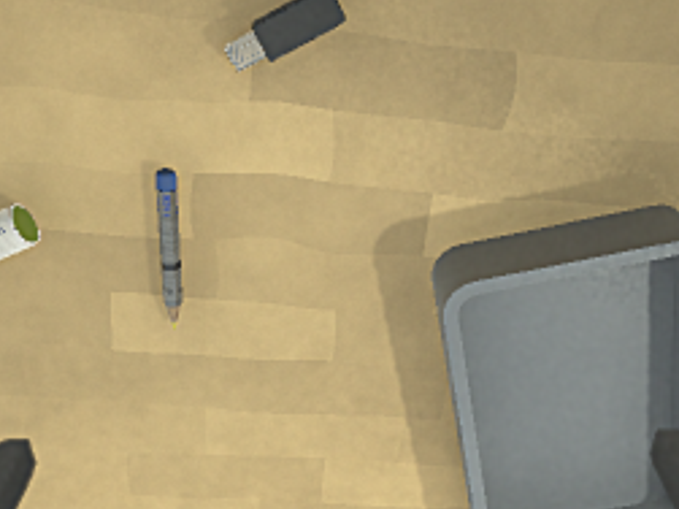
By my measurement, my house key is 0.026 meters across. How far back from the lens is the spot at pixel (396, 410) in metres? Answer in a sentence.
Its depth is about 0.441 meters.

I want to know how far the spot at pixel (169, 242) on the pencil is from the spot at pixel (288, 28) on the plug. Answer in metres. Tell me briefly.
0.119 meters

